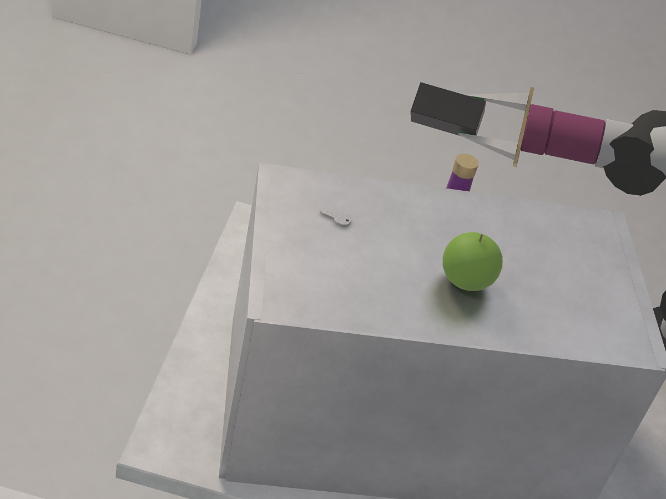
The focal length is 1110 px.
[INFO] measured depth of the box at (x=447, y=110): 1.69 m
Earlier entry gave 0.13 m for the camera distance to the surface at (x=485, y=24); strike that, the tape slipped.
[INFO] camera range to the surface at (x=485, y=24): 3.96 m
